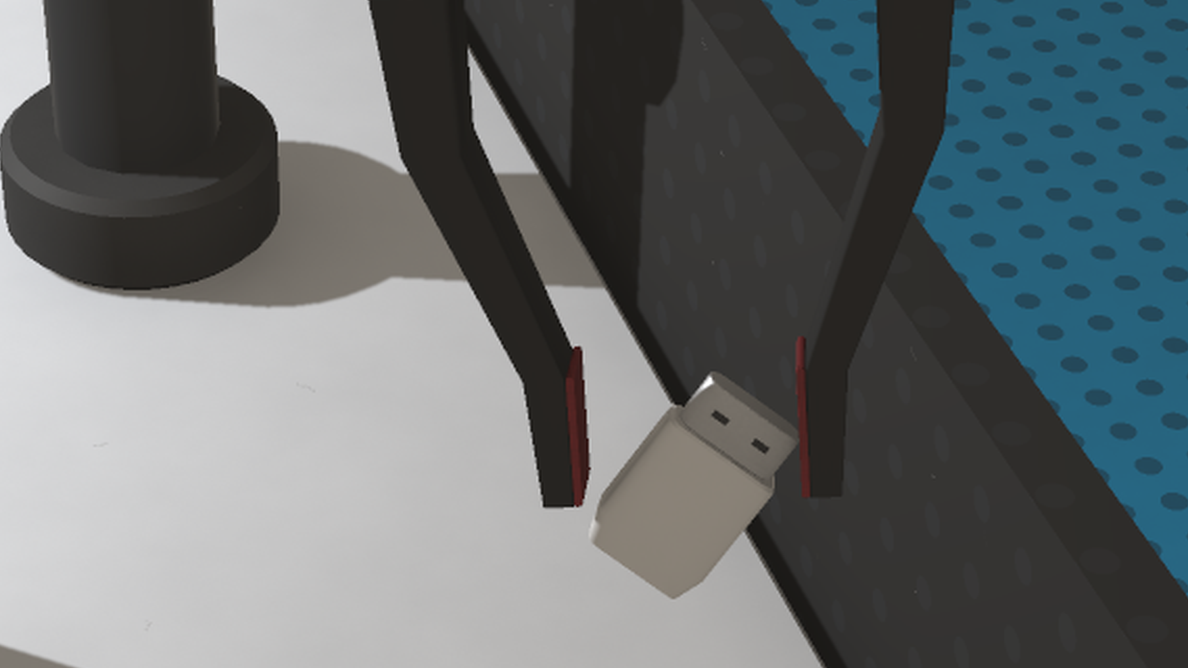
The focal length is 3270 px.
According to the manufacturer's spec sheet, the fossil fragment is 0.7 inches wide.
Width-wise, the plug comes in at 0.9 inches.
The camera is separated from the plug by 23.3 inches.
